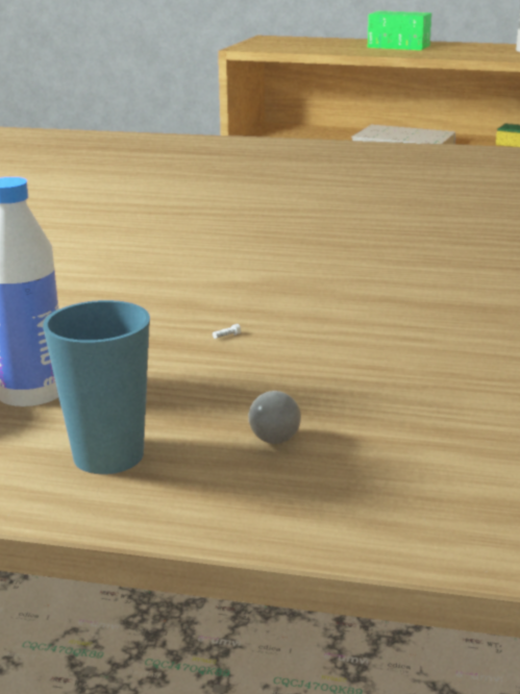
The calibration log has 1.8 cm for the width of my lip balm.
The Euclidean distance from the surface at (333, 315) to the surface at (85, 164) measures 69.9 cm.
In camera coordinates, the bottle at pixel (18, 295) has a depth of 76.1 cm.
